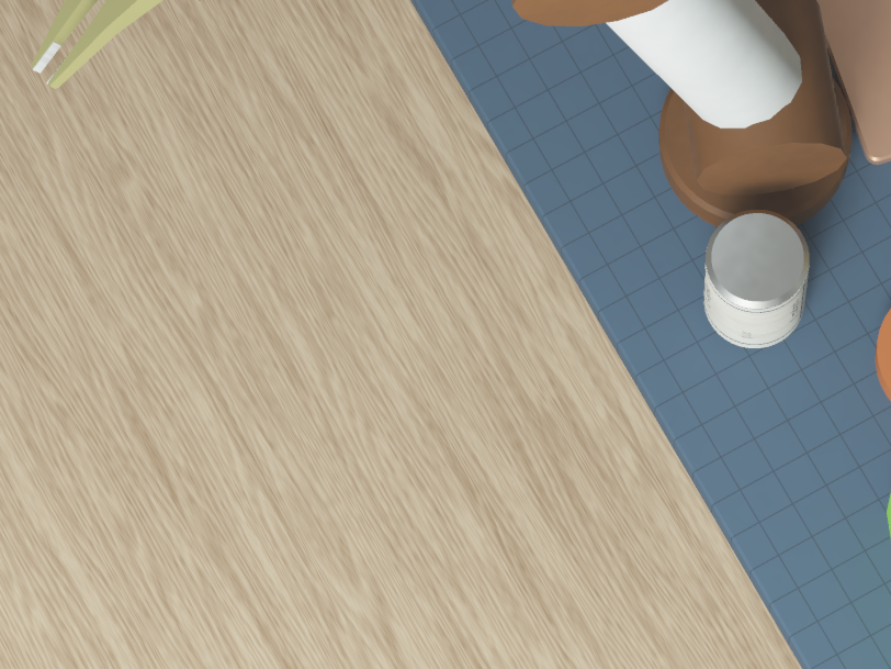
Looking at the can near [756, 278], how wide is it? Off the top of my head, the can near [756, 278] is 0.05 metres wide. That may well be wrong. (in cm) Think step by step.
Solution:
Depth ≈ 307.7 cm
Opposite edges: (705, 279), (807, 279)
Size in pixels = 807 - 705 = 102 px
Focal length ≈ 4340 px
Physical size = depth · size in pixels / focal length = 307.7 · 102 / 4340 = 7.2 cm
